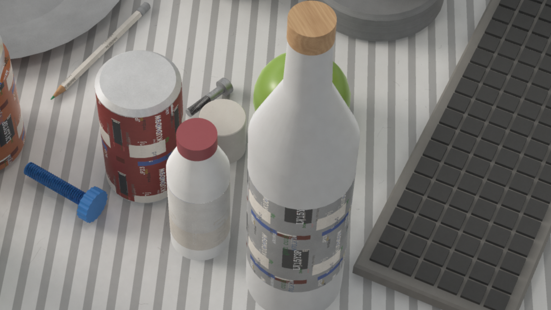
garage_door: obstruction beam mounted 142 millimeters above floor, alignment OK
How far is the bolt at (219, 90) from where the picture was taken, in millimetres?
1140 millimeters
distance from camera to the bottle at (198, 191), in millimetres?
974 millimeters
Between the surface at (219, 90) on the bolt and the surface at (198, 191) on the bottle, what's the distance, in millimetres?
186 millimeters
